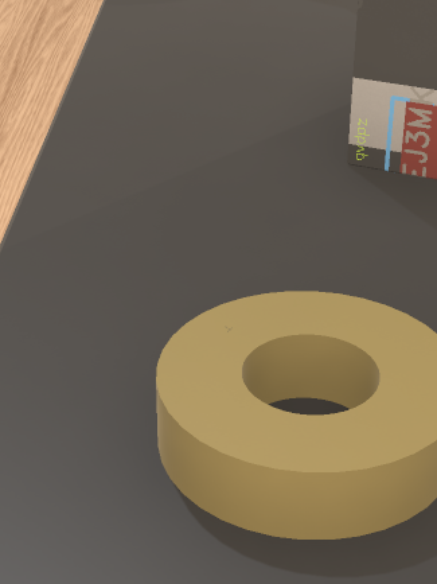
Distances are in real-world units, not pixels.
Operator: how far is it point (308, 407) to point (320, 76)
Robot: 21cm.
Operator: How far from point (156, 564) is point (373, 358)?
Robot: 7cm.
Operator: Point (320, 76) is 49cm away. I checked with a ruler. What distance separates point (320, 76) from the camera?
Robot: 49cm.
